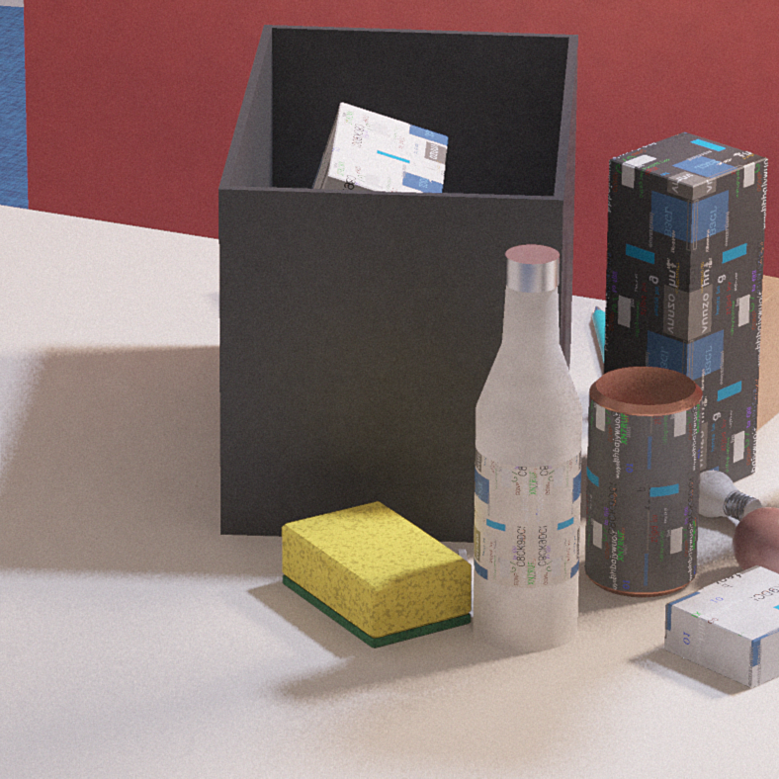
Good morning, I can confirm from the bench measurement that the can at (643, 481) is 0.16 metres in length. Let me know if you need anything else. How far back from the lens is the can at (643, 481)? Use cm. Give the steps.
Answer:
True span = 16.0 cm (from the question)
Edges: (640, 596), (646, 367)
Apparent span = √((646 − 640)² + (596 − 367)²) = 229 px
Focal length ≈ 4900 px
Distance from the camera = focal length × true span / apparent span = 4900 × 16.0 / 229 = 342.4 cm
